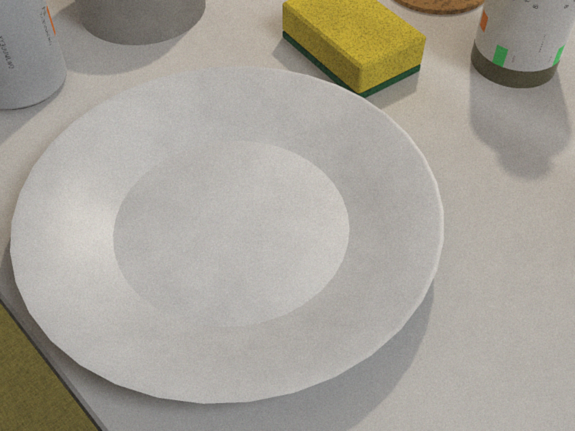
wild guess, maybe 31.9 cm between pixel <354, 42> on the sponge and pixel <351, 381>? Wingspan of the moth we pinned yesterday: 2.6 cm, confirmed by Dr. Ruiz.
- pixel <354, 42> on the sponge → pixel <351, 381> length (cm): 23.4
